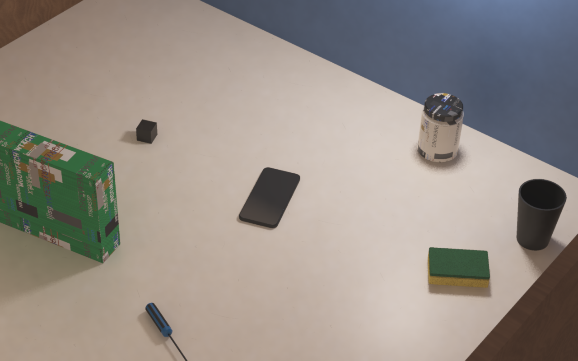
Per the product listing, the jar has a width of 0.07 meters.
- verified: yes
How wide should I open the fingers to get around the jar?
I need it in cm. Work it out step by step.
Physical size ≈ 7.0 cm (from the question)
So the width is 7.0 cm.
